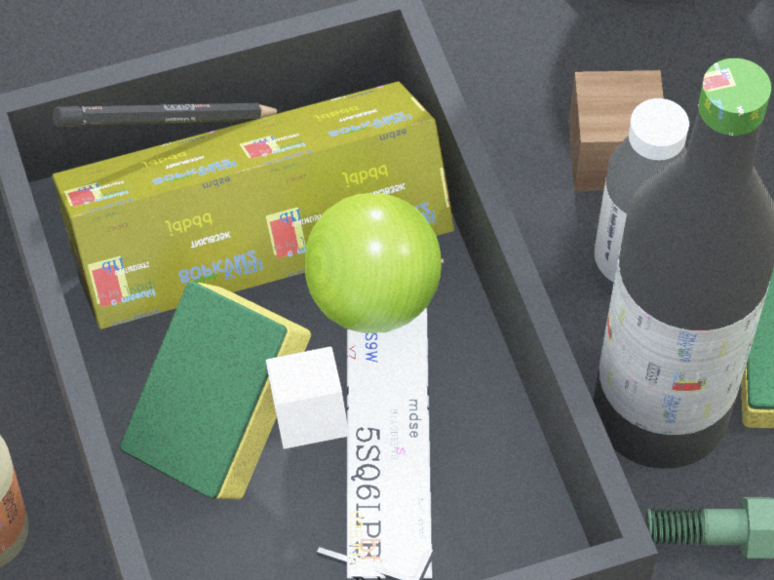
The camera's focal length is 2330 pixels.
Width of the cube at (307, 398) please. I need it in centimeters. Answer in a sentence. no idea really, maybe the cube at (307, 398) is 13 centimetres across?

I'd put it at 3 centimetres.

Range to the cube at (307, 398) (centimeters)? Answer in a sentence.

Its depth is about 120 centimetres.

